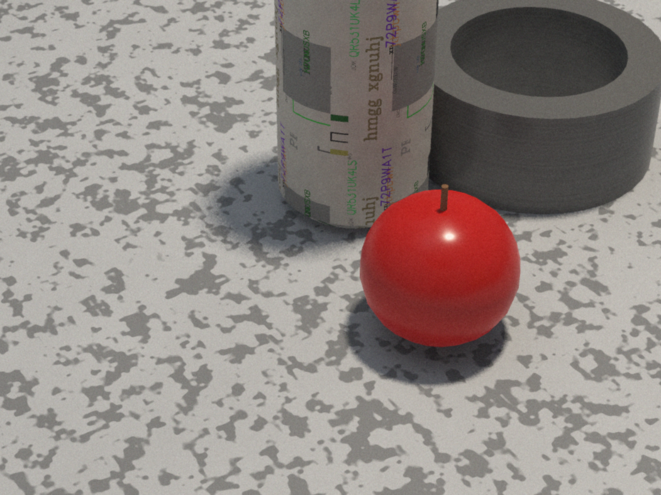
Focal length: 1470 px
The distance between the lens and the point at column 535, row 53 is 68.2 cm.
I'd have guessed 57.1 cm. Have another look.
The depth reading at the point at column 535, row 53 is 68.2 cm.
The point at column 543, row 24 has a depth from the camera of 67.3 cm.
